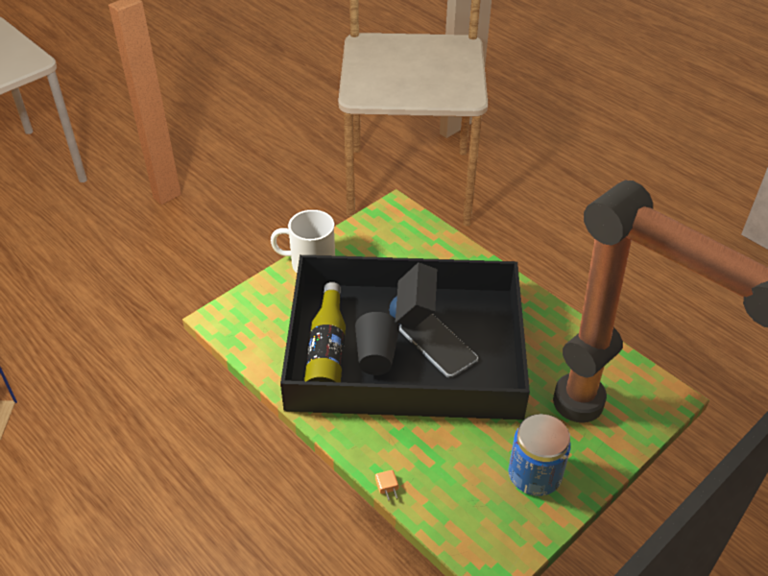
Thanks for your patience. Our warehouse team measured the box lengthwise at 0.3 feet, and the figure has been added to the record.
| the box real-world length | 0.3 feet |
